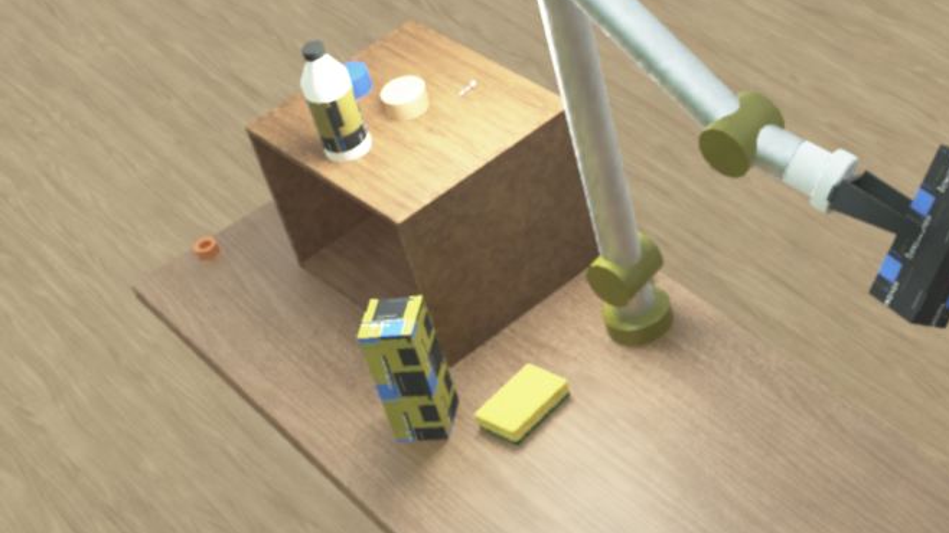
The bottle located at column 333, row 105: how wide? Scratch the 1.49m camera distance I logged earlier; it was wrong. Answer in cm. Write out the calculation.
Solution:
Distance ~ 321.6 cm
Edges: (309, 108), (354, 92)
Size in pixels = sqrt((354 - 309)**2 + (108 - 92)**2) = 48 px
Focal length ~ 2430 px
Physical size = distance * size in pixels / focal length = 321.6 * 48 / 2430 = 6.4 cm
